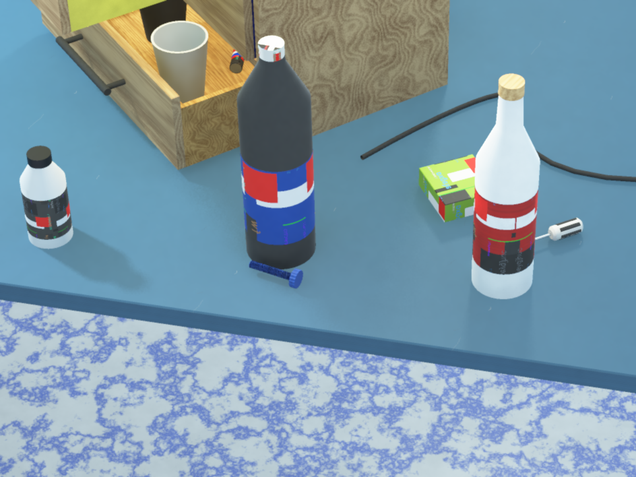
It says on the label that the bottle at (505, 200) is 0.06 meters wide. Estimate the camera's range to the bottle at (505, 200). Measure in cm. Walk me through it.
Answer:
Actual size = 6.0 cm, as given
Endpoints: (475, 185), (537, 188)
Size in the image = sqrt((537 - 475)^2 + (188 - 185)^2) = 62 px
Focal length: about 1910 px
Depth = focal length * actual size / size in the image = 1910 * 6.0 / 62 = 184.8 cm
